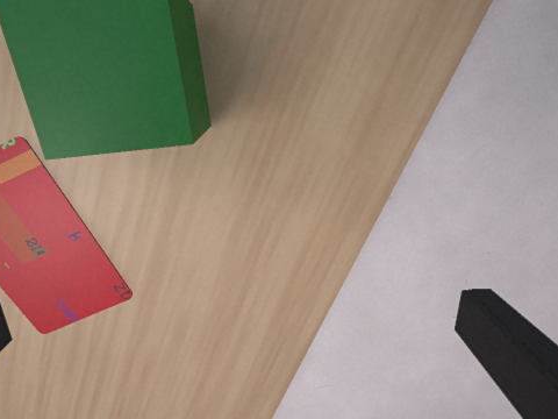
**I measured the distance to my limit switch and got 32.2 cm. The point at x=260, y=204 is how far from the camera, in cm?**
15.4

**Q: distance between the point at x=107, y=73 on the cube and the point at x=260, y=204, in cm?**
8.1

